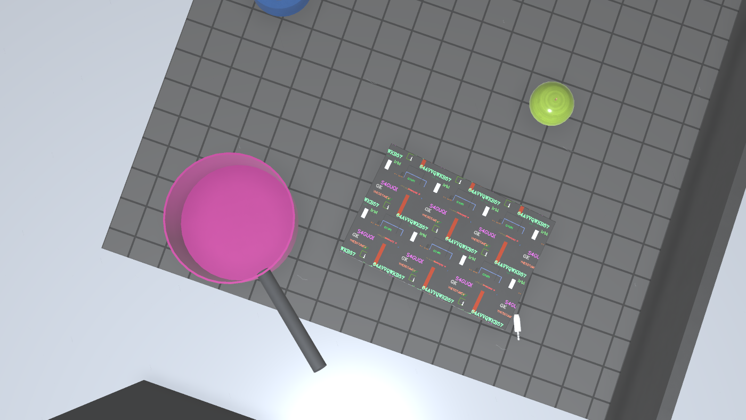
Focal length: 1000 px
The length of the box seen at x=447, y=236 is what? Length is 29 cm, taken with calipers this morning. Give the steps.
Physical size ≈ 29.0 cm (given)
There's nothing to calculate: the length is 29.0 cm.
